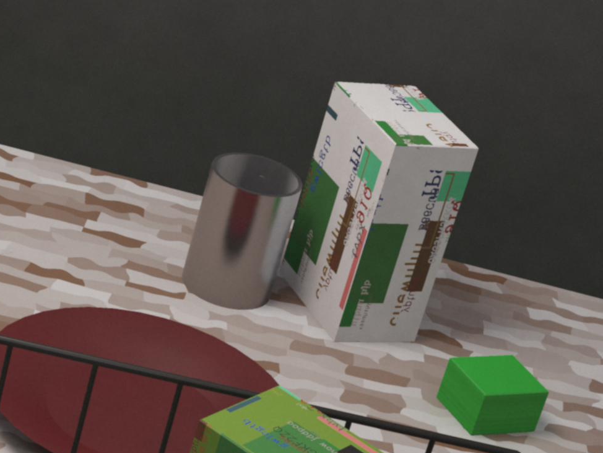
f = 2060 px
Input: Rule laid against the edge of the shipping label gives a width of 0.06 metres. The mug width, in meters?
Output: Maybe 0.07 metres.
